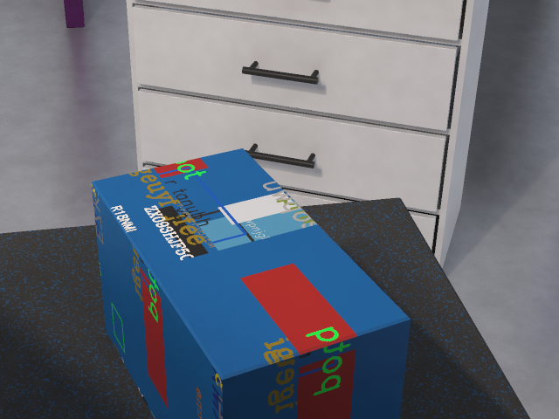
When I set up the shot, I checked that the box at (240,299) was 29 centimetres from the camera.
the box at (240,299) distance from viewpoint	29 centimetres
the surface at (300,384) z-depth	28 centimetres
